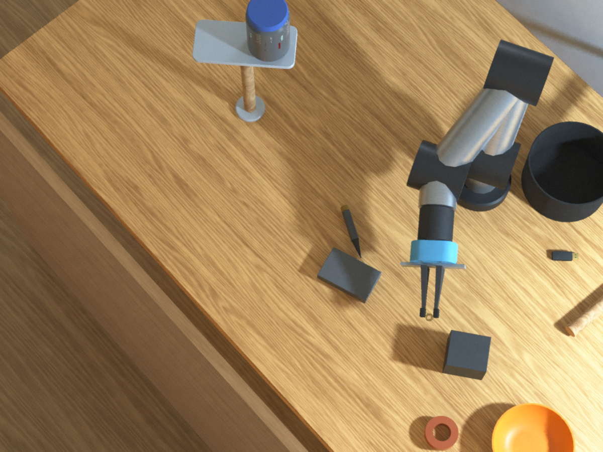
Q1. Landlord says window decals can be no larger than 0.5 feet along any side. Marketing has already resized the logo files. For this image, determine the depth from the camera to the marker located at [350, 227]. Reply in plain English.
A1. Measured from the camera, the marker located at [350, 227] is 7.7 feet away.

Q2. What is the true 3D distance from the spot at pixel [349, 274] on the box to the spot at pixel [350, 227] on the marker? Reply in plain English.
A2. The spot at pixel [349, 274] on the box and the spot at pixel [350, 227] on the marker are 0.3 feet apart.

